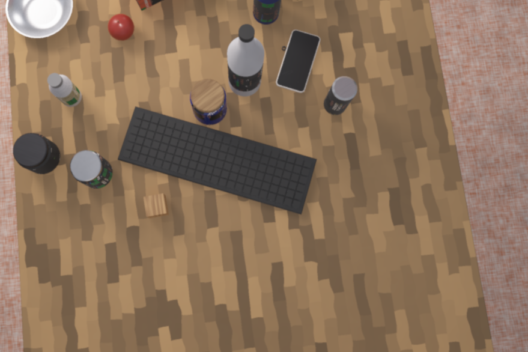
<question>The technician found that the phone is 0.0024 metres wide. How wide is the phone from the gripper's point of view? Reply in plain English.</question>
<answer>That 0.0024 metres doesn't fit this picture. I'd estimate 0.07 metres.</answer>
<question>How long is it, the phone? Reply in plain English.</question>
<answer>It comes to about 0.14 metres.</answer>
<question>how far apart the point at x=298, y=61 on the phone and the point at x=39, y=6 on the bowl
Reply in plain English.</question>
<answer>That's roughly 0.64 metres.</answer>
